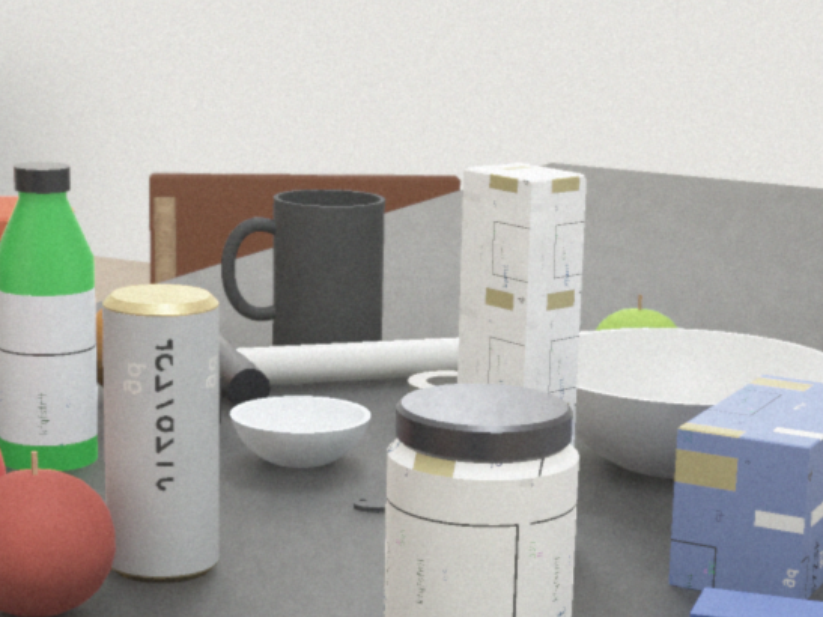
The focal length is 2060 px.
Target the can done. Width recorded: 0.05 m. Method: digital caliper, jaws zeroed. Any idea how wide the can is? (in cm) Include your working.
True span = 5.0 cm (from the question)
No estimate is needed, so the answer is 5.0 cm.
